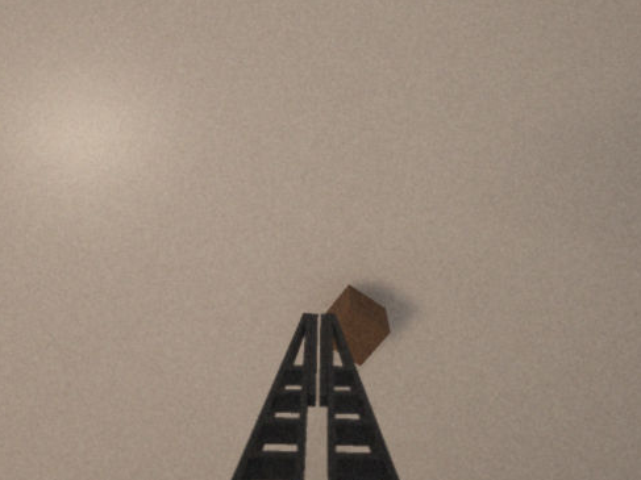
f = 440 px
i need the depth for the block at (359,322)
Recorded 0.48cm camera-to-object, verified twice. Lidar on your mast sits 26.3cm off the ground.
That 0.48cm doesn't fit this picture. I'd estimate 27.5cm.

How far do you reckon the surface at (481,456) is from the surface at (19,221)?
38.4cm

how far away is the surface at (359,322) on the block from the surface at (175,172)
15cm

